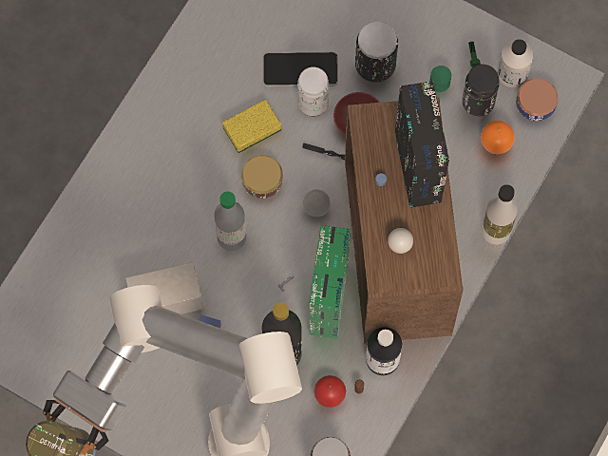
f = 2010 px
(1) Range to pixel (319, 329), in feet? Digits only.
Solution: 13.1
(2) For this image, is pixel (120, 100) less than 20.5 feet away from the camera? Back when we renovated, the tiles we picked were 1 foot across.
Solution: yes
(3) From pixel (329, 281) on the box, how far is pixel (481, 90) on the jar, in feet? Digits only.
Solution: 1.8
